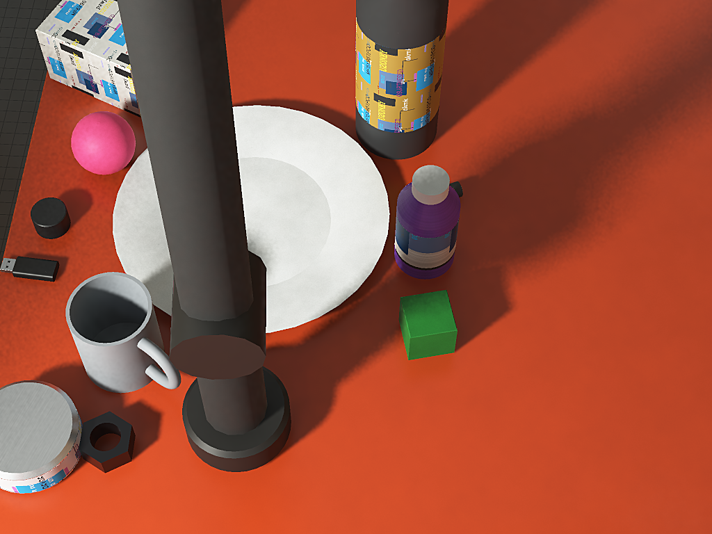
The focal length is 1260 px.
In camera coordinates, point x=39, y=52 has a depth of 2.044 m.
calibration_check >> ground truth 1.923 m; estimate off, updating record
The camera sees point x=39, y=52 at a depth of 1.923 m.
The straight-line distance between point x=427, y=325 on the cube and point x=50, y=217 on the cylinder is 0.324 m.
